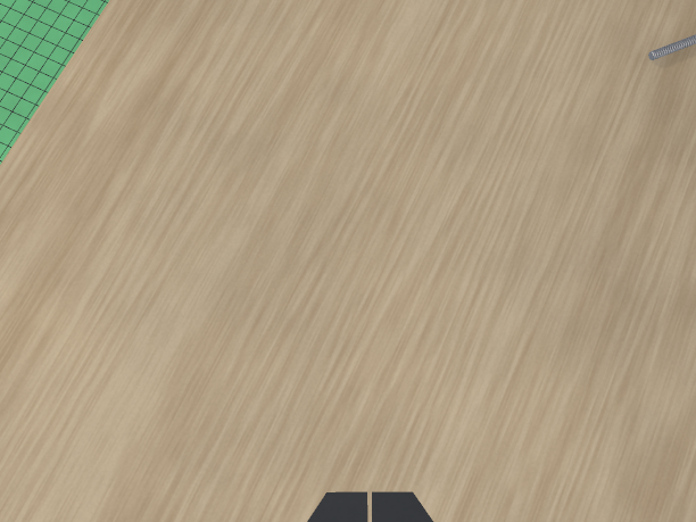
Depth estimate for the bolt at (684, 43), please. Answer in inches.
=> Estimated at 8.6 in.
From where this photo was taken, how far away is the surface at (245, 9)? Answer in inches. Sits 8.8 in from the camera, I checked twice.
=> 8.8 in from the camera.
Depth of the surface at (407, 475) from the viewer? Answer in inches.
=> 7.3 in from the camera.
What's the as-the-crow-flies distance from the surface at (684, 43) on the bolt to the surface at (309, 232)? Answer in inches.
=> I get 5.4 in.
